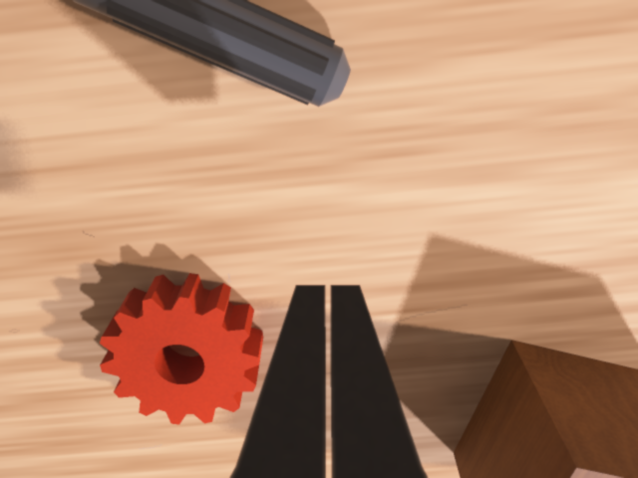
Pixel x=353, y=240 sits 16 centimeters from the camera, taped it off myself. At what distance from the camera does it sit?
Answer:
16 centimeters
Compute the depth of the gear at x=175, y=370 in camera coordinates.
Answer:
about 17 centimeters
